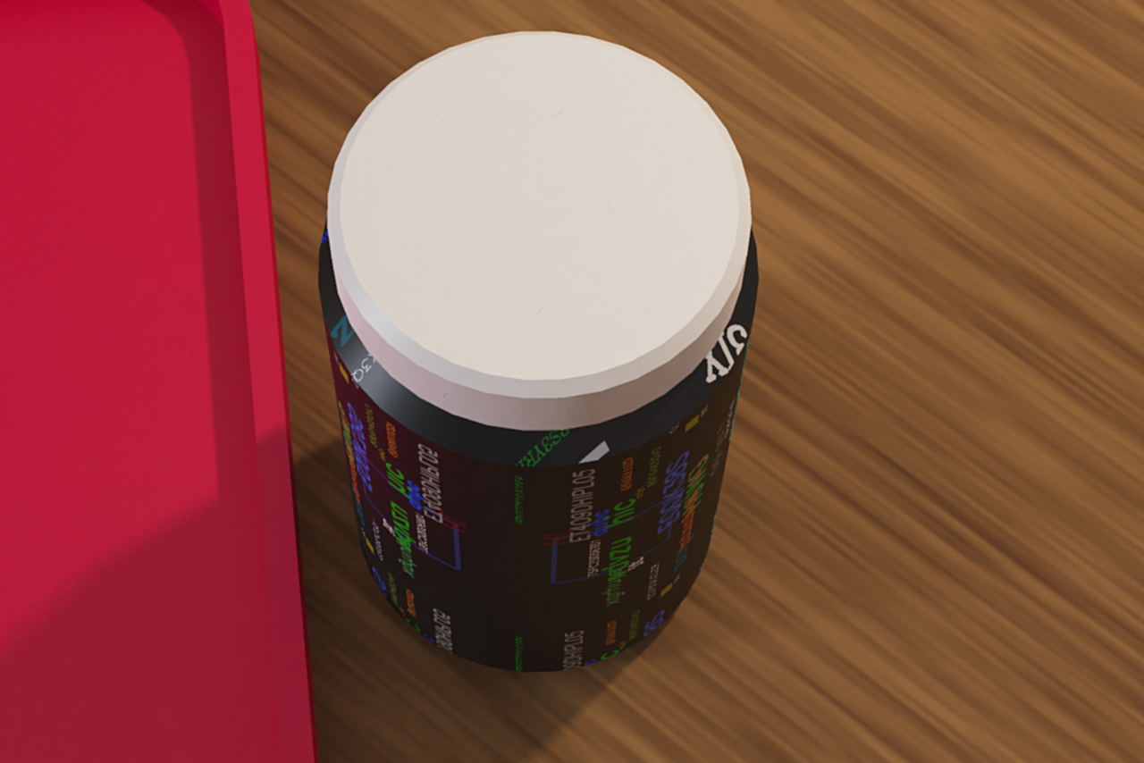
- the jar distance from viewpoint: 343 millimeters
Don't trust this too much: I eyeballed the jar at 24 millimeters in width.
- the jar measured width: 66 millimeters
